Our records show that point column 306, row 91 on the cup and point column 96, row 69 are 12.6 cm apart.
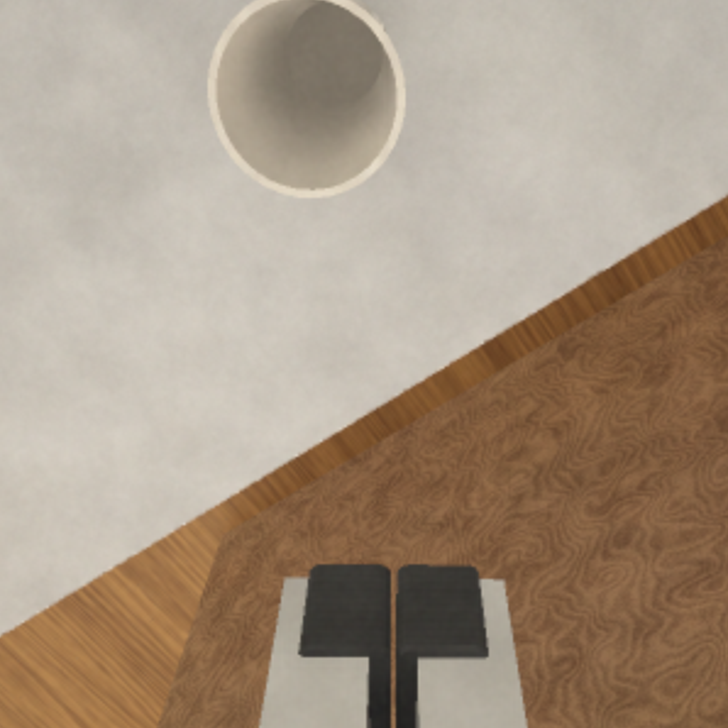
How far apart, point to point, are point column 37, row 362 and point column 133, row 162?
About 16.1 cm.

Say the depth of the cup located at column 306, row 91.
About 60.9 cm.

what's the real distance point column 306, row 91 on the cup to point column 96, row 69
12.6 cm.

